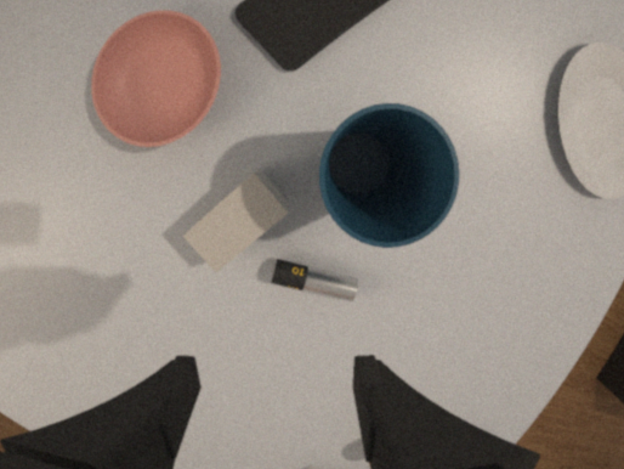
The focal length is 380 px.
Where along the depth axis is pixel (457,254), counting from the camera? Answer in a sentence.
It's 0.325 meters away.
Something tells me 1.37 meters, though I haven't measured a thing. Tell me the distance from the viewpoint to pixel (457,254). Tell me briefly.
0.325 meters from the camera.
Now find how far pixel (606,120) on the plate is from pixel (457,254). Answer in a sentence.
I get 0.221 meters.
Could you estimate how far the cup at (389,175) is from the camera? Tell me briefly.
Roughly 0.295 meters from the viewpoint.
